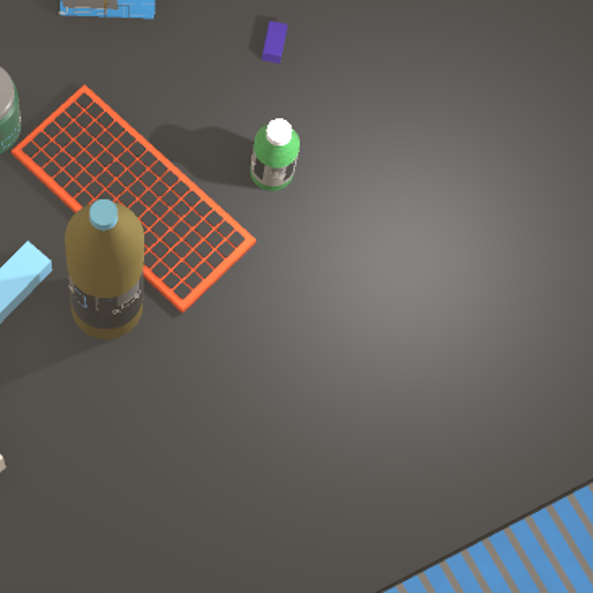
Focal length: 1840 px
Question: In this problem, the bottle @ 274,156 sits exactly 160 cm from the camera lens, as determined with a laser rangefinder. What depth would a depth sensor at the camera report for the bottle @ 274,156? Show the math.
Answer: Distance: about 160.0 cm (as stated)
Answer: 160.0 cm
